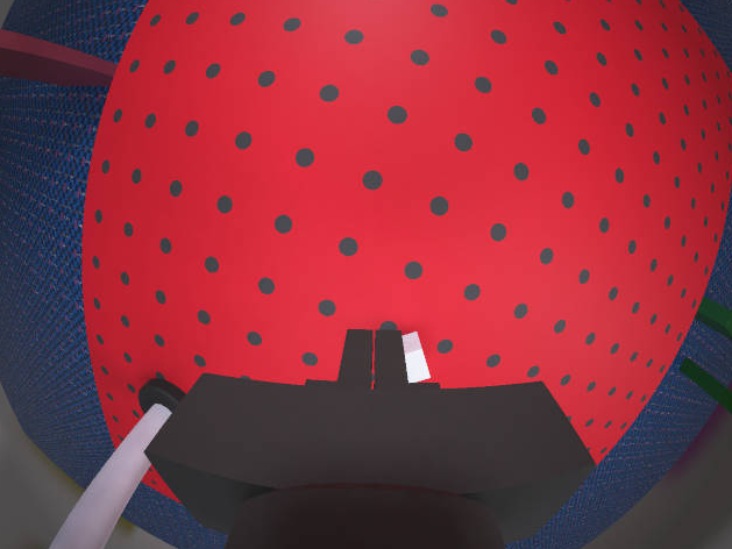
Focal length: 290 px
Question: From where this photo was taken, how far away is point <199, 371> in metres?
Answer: 0.273

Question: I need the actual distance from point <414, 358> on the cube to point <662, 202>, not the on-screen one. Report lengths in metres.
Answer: 0.339

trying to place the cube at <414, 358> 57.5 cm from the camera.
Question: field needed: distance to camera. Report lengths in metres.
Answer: 0.225

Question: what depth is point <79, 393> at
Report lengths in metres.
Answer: 1.307

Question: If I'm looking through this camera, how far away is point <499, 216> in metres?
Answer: 0.222

